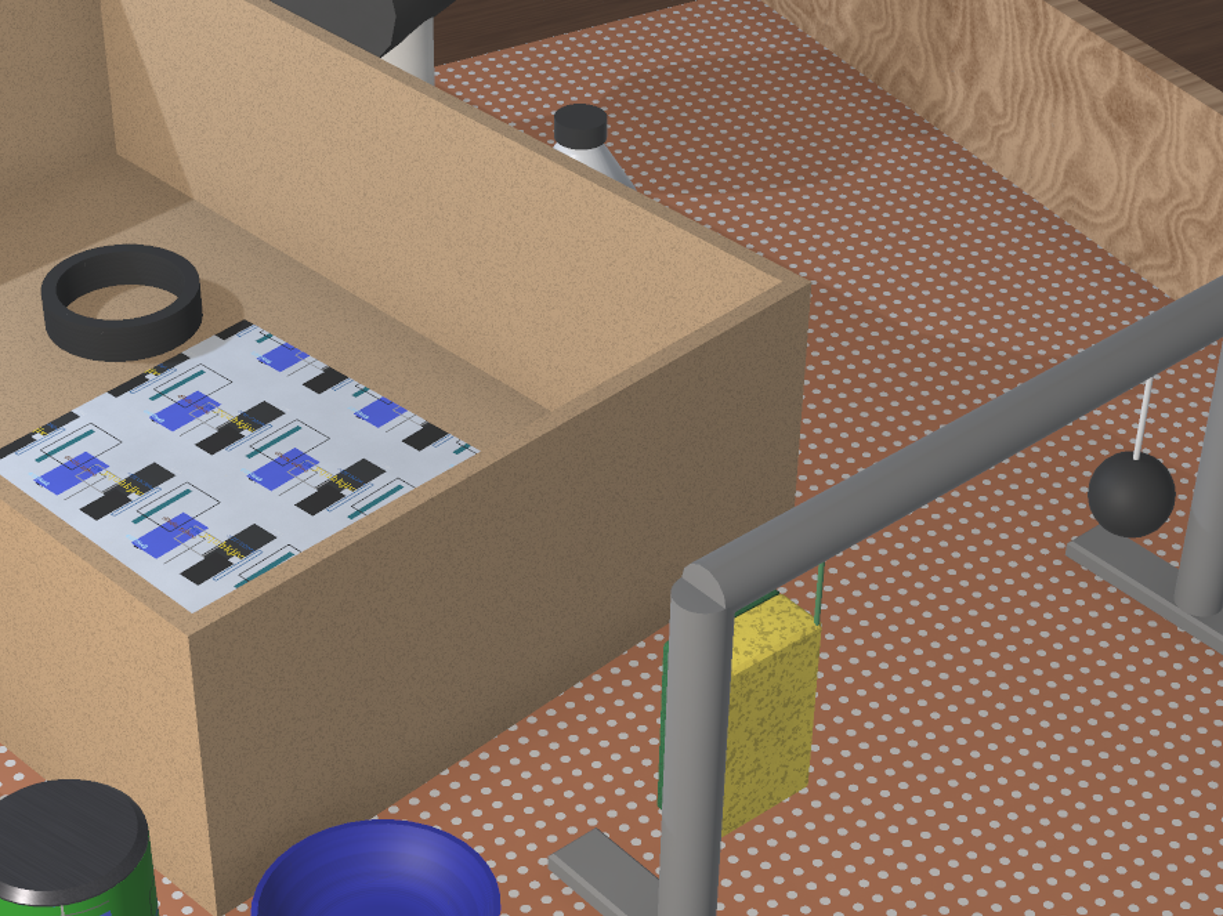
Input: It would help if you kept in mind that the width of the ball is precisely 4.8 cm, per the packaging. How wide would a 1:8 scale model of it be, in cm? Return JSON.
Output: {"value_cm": 0.6}
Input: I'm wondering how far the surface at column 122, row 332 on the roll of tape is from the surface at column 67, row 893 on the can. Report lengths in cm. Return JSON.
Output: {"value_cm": 63.4}
